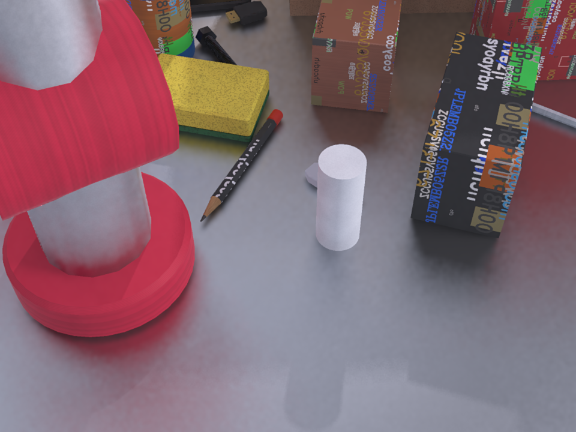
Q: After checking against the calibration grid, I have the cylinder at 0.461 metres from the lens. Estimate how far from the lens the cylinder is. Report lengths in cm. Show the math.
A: Depth: about 46.1 cm (your figure)
Answer: 46.1 cm
